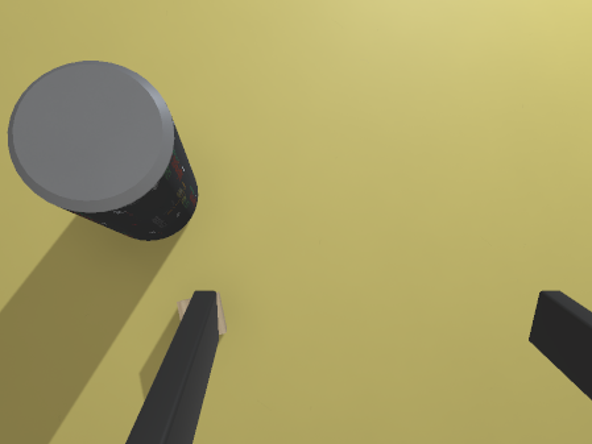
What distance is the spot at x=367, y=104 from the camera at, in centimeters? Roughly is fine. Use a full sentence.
The spot at x=367, y=104 sits 32 centimeters from the camera.
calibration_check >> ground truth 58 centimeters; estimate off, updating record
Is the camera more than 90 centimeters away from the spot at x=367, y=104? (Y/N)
N
